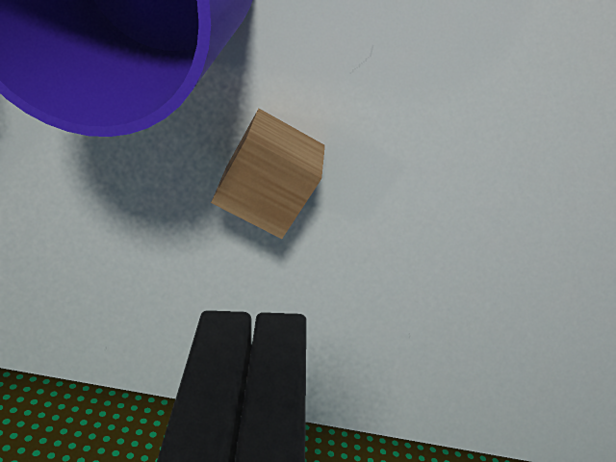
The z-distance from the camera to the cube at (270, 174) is 22.1 centimeters.
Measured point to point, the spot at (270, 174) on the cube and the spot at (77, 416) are 61.9 centimeters apart.
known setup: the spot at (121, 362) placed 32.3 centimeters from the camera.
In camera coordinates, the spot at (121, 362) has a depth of 32.3 centimeters.
